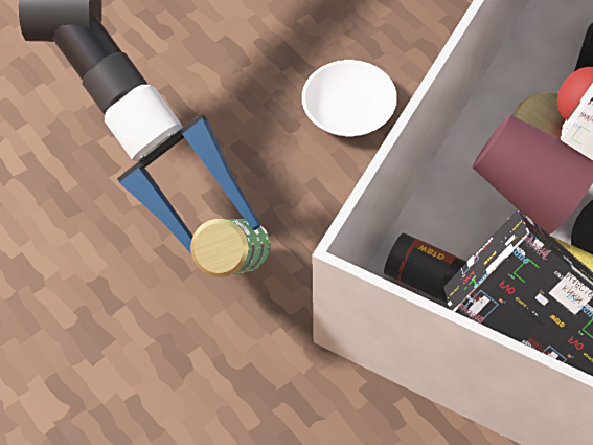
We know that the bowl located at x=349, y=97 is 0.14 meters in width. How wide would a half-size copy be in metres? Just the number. 0.07
